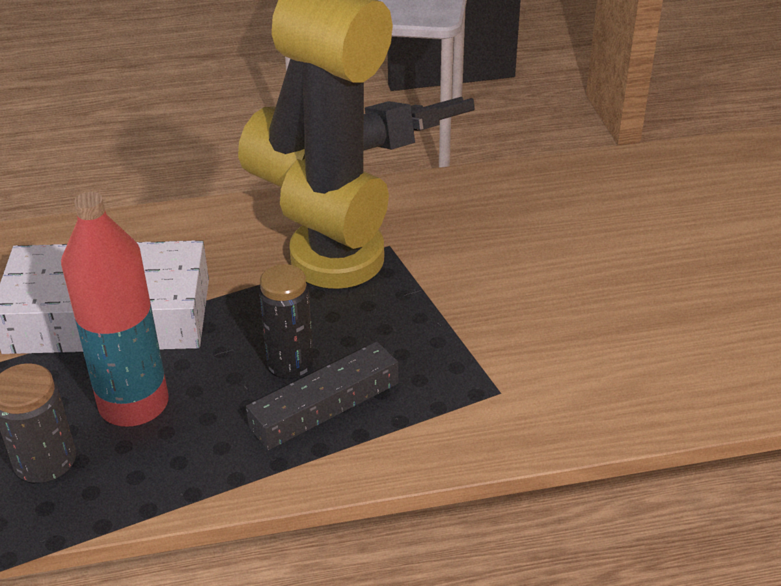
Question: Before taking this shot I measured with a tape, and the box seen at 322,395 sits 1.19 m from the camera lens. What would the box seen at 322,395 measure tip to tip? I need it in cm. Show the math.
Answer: Distance from the camera = 119.0 cm (from the question)
Opposite edges: (252, 430), (395, 359)
Size in pixels = √((395 - 252)² + (430 - 359)²) = 160 px
Focal length ≈ 1150 px
Physical size = distance from the camera × size in pixels / focal length = 119.0 × 160 / 1150 = 16.6 cm
